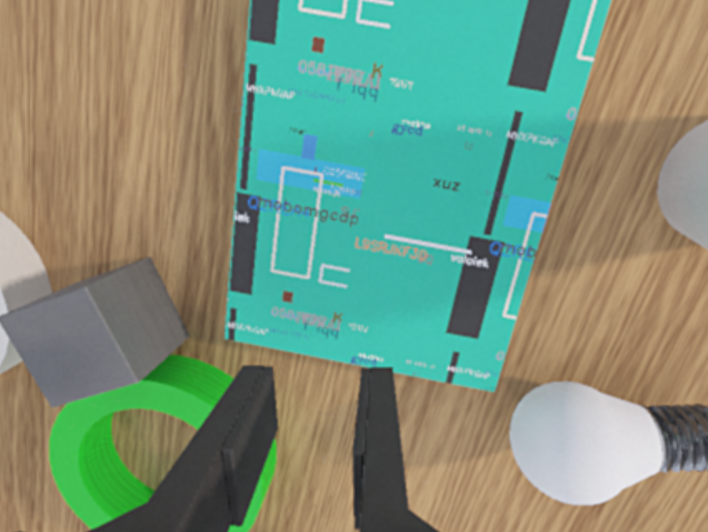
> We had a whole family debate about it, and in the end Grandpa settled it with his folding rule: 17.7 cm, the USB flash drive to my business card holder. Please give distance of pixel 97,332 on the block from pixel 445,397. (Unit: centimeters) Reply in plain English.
Around 15.1 cm.
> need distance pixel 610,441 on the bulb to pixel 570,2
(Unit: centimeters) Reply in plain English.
About 15.5 cm.
